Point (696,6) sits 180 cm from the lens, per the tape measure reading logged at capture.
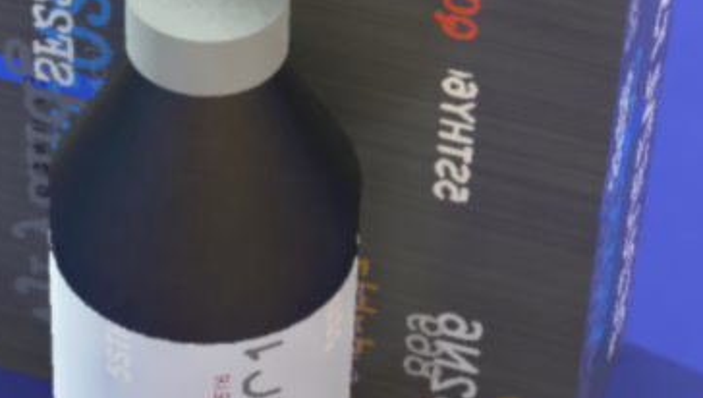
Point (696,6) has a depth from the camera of 180 cm.
